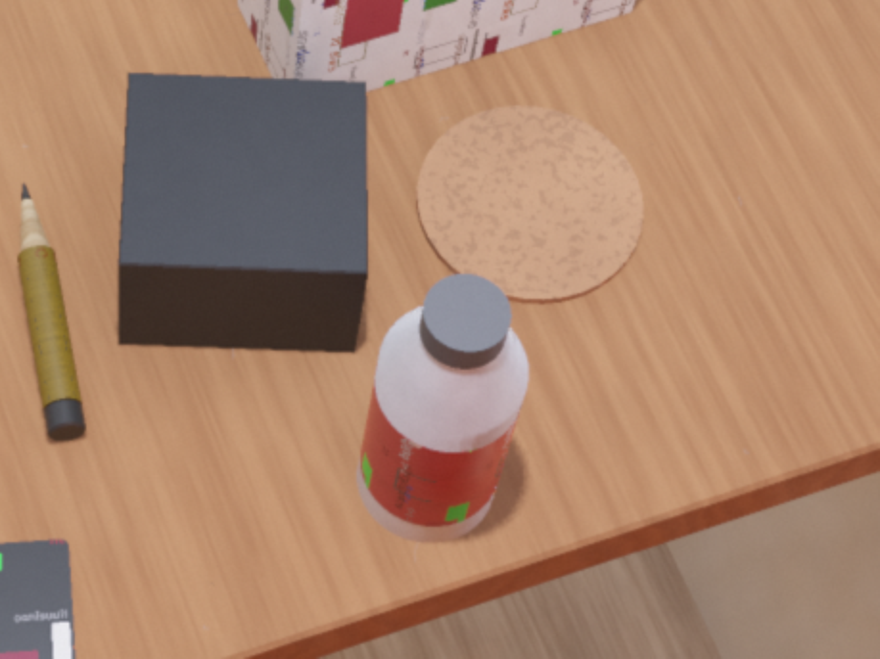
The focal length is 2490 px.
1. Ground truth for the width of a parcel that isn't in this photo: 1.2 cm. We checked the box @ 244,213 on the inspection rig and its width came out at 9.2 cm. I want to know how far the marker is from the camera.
95.7 cm
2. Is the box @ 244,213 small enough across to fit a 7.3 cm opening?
no
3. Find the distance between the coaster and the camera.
101.1 cm
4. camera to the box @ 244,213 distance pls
93.2 cm
